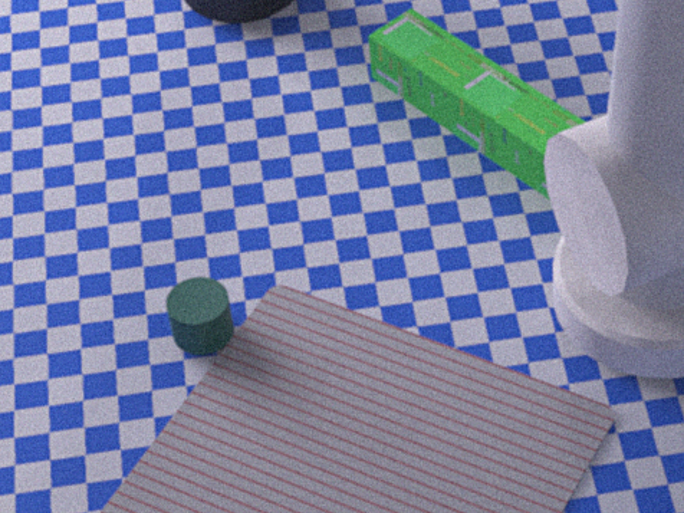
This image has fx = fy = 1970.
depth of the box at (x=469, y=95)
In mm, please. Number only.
1327
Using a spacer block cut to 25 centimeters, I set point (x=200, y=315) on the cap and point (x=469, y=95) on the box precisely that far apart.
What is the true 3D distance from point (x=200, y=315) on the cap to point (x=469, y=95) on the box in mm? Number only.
250
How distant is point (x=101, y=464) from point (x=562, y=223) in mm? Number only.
315
